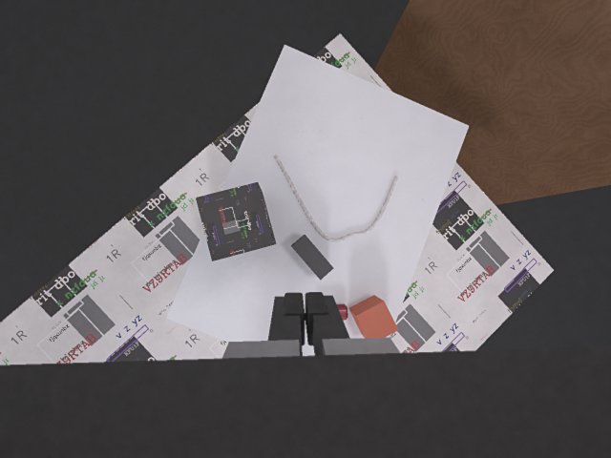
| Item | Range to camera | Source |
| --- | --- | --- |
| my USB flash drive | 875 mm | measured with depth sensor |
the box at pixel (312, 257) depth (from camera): 370 mm
